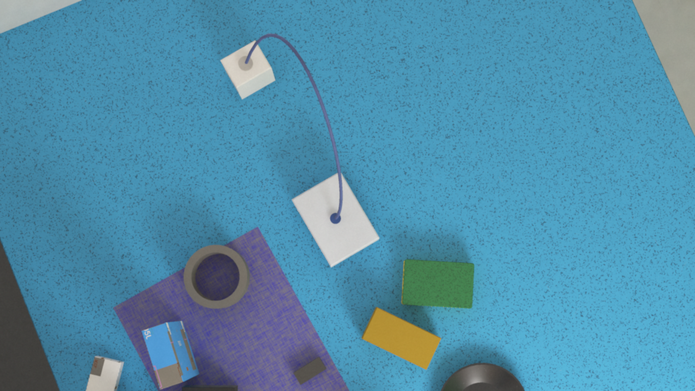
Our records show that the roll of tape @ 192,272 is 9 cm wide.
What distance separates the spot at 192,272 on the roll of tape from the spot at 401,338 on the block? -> approximately 30 cm
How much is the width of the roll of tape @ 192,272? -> 9 cm
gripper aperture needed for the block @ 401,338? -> approximately 5 cm
